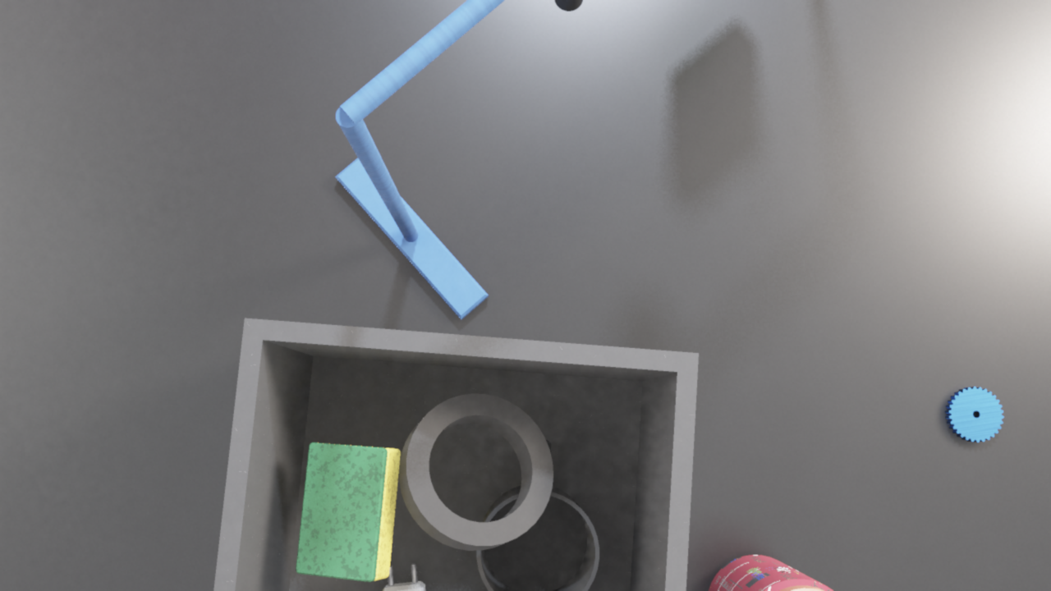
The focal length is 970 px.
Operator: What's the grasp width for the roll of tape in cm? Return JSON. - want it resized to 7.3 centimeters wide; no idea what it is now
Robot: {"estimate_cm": 11.1}
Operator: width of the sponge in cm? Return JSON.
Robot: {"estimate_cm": 6.3}
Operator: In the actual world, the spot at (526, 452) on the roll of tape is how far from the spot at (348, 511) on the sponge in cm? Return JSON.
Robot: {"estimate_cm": 13.2}
